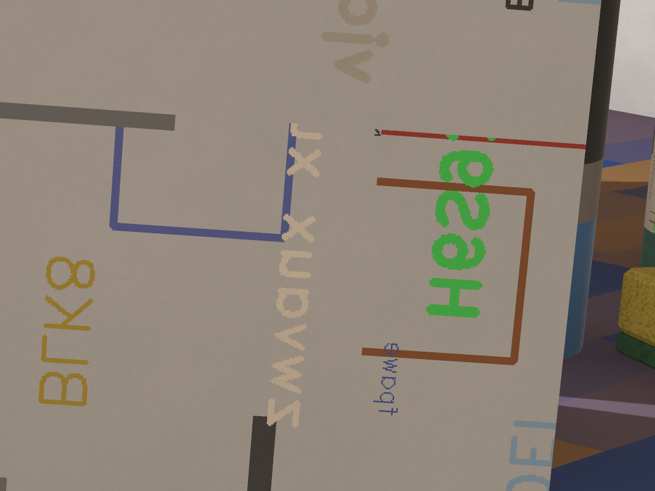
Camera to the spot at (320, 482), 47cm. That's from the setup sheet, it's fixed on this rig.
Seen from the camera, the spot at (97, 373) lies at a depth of 46.3cm.
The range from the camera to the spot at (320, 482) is 47cm.
